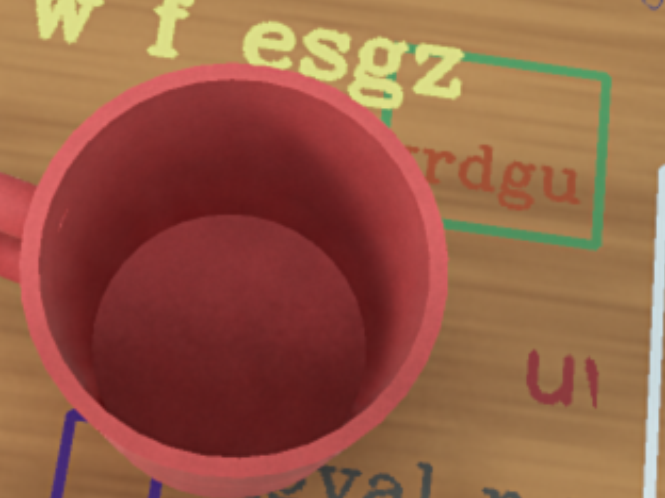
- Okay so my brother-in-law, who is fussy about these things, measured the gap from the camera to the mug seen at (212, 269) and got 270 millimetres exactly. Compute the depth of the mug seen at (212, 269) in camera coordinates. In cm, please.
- 27cm
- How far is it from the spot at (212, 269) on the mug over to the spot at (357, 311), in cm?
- Roughly 3.8cm
